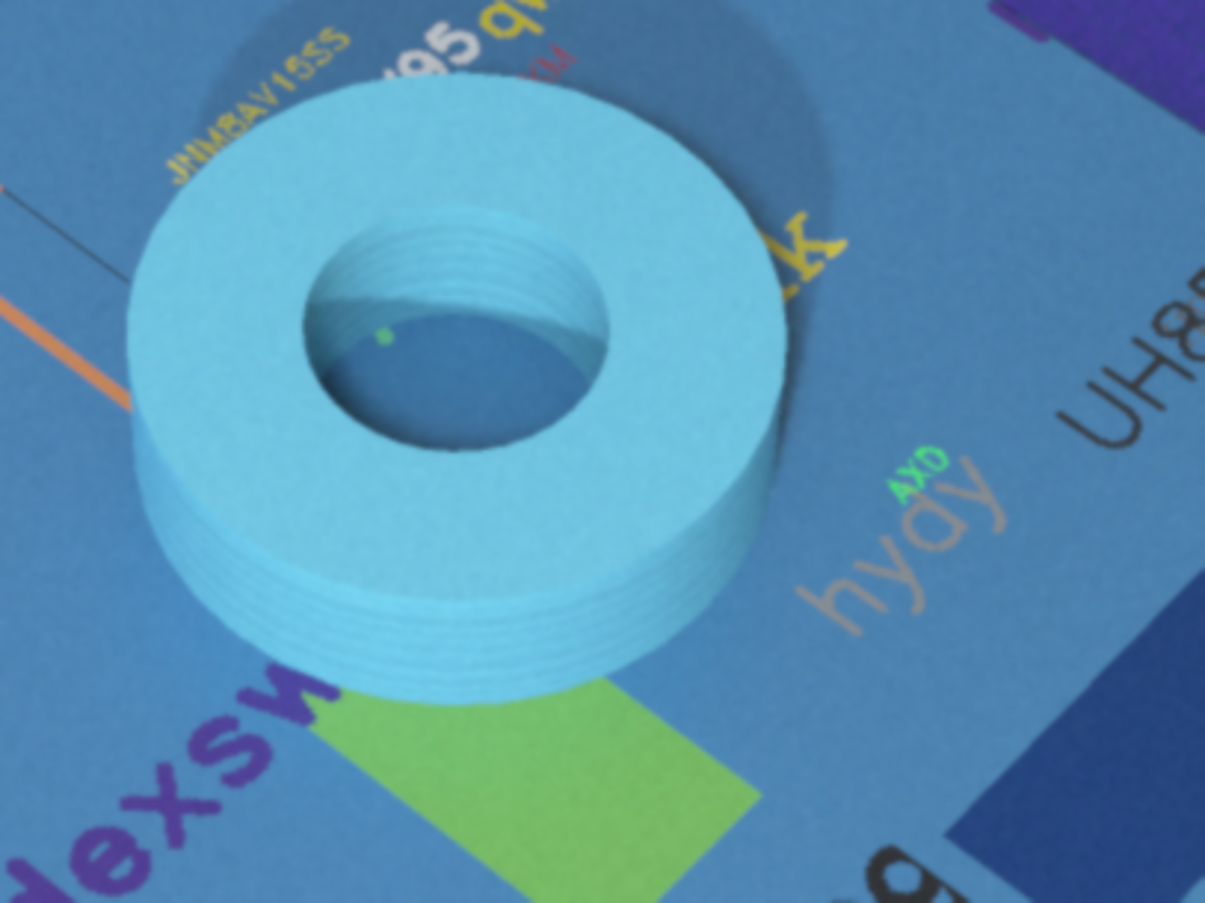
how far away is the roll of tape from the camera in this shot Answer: 53.2 centimeters
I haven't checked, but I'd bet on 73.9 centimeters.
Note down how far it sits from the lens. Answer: 53.2 centimeters
